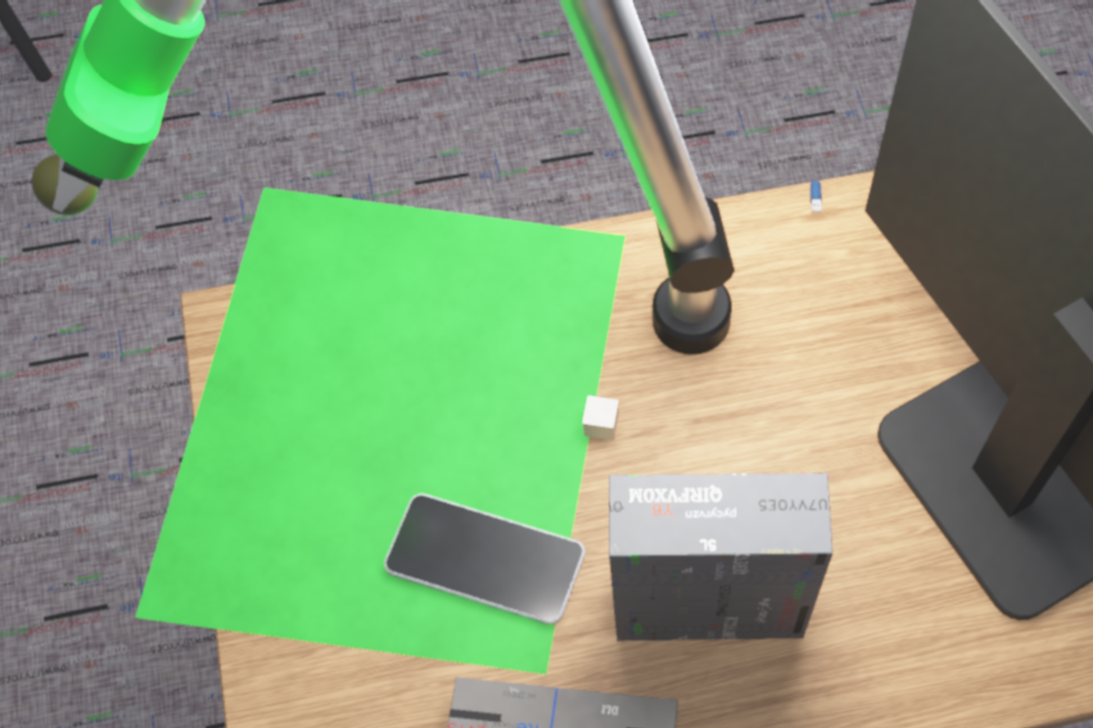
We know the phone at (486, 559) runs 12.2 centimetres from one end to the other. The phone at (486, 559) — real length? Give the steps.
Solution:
True span ≈ 12.2 cm (given)
So the length is 12.2 cm.
